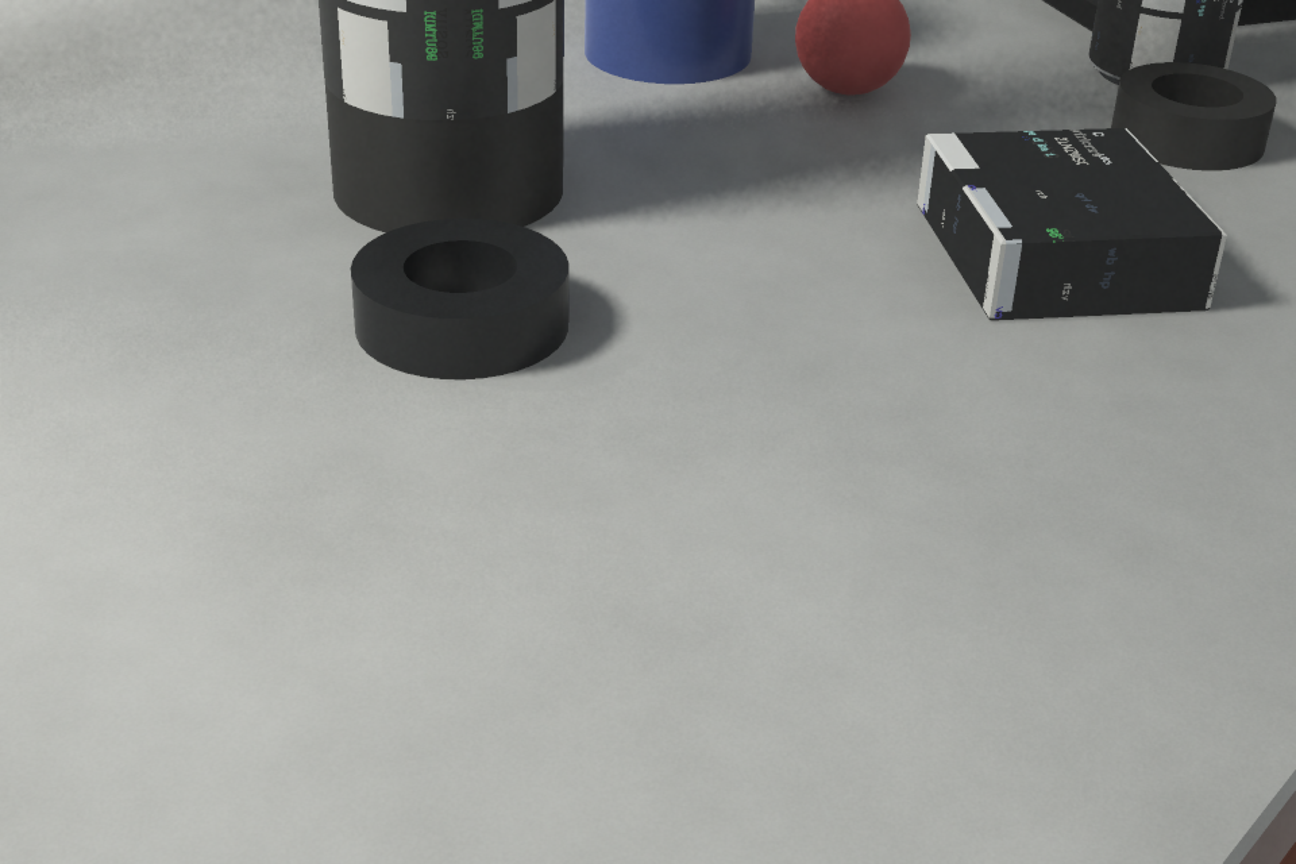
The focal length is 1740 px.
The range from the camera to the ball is 0.628 metres.
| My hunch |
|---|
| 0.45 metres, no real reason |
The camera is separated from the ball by 0.628 metres.
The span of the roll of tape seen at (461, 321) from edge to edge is 0.059 metres.
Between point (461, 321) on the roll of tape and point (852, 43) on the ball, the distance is 0.234 metres.
